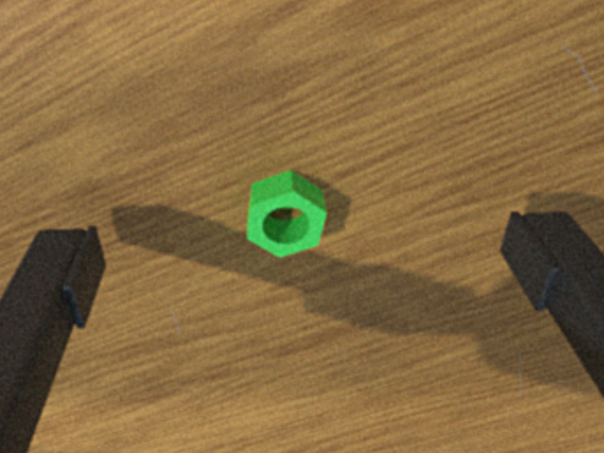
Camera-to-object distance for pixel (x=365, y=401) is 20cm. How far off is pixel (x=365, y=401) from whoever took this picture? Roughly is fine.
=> 20cm
